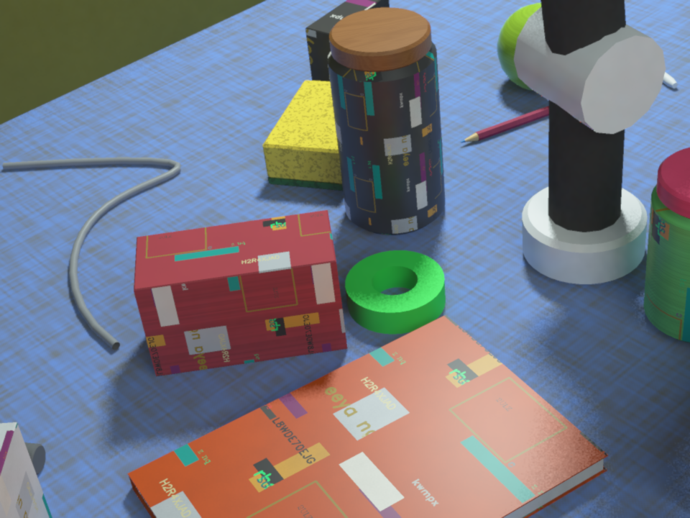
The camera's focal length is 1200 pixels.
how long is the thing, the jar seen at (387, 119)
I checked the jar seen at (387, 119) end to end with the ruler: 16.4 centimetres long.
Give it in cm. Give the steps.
Physical size = 16.4 cm, as given
There's nothing to calculate: the length is 16.4 cm.
